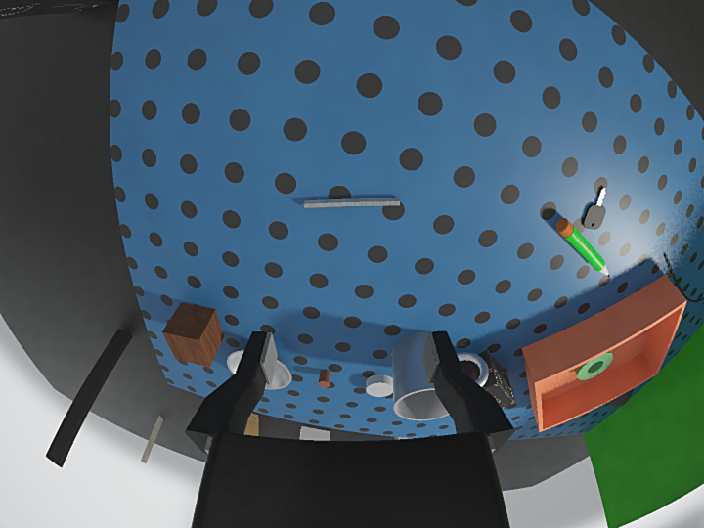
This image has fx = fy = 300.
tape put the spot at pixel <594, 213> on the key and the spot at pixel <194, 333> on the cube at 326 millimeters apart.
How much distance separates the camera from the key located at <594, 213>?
170 millimeters from the camera.
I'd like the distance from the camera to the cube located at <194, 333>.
The camera is 222 millimeters from the cube located at <194, 333>.
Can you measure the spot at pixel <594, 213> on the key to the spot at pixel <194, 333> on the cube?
That's given as 326 millimeters.
